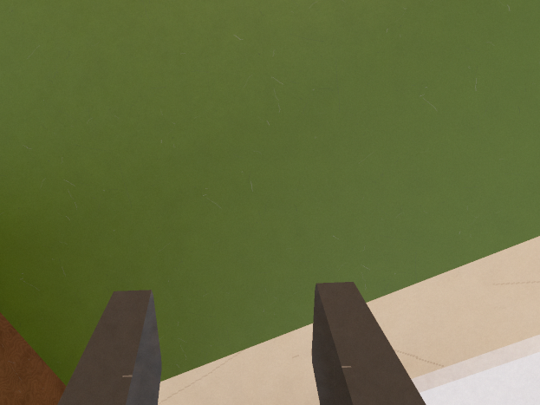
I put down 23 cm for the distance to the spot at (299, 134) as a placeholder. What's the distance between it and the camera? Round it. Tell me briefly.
Its depth is about 75 cm.
